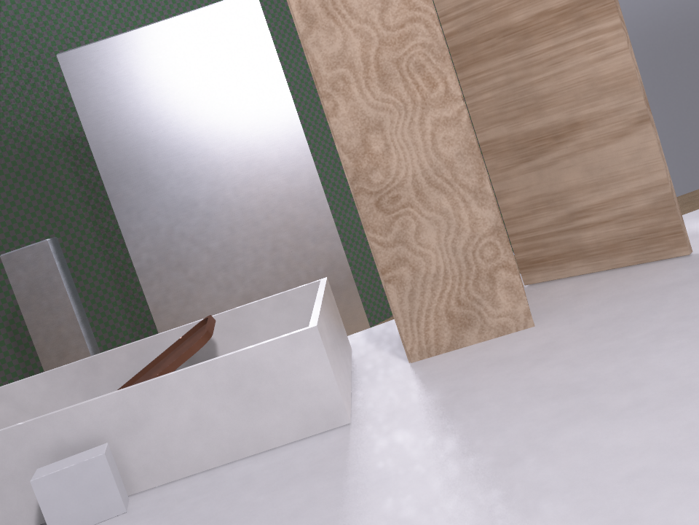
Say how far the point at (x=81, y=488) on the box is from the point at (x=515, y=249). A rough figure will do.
About 78 centimetres apart.
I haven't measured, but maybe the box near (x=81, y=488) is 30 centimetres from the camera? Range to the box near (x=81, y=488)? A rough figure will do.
It's about 104 centimetres away.
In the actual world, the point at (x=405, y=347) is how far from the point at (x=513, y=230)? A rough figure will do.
The distance is about 33 centimetres.
